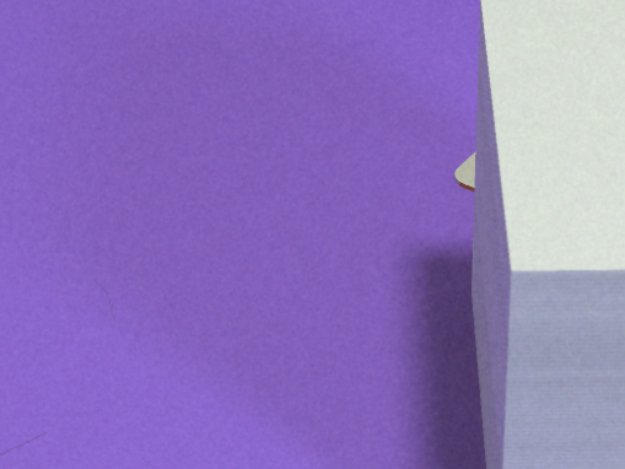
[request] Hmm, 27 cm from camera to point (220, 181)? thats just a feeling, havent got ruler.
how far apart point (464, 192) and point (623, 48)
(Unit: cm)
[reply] roughly 6.5 cm
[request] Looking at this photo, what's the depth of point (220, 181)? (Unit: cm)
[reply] roughly 33.1 cm
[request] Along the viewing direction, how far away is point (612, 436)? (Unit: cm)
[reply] roughly 24.3 cm
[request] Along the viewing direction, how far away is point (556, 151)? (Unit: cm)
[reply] roughly 24.8 cm
